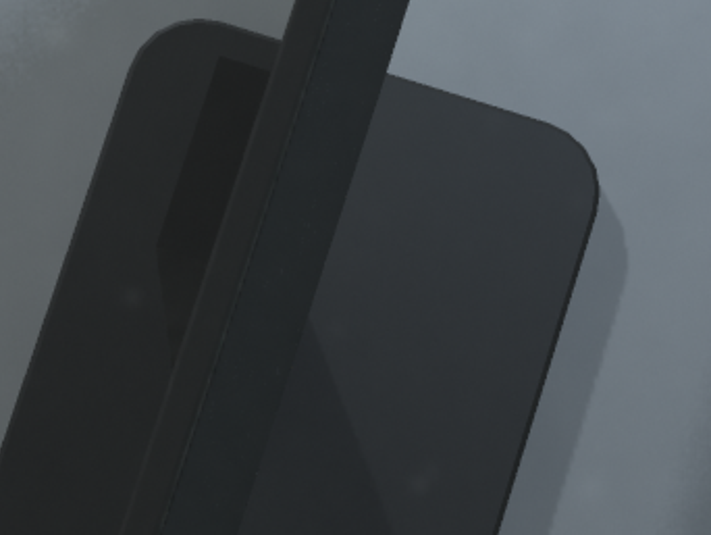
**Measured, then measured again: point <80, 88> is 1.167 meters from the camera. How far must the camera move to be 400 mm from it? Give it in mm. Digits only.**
767

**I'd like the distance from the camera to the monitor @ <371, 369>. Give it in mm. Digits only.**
1140

